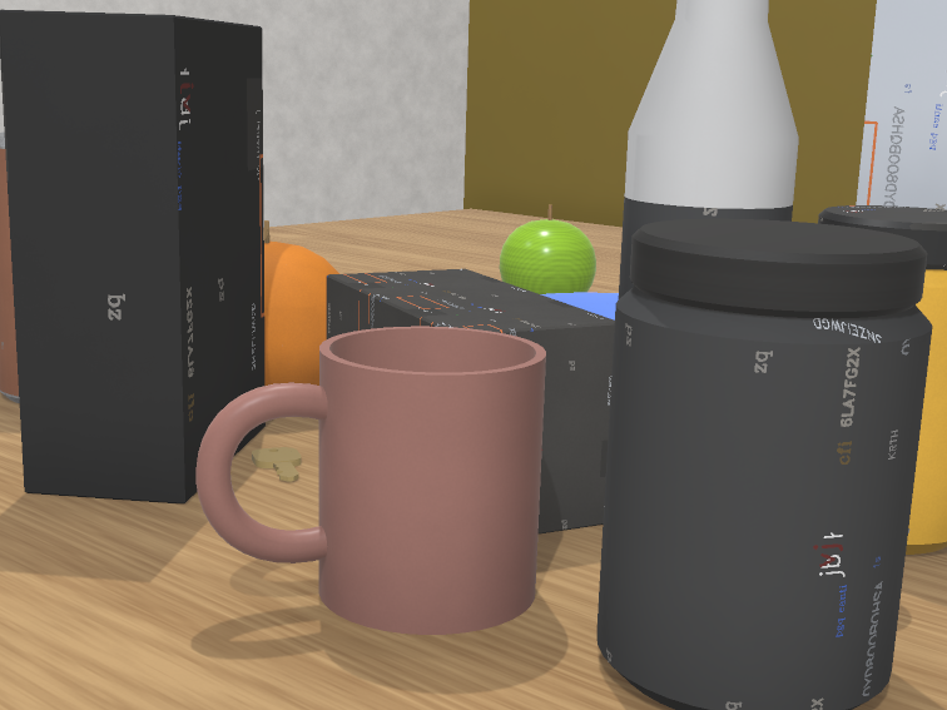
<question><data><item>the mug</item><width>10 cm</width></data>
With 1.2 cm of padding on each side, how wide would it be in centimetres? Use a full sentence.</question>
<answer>It works out to 12.4 cm.</answer>
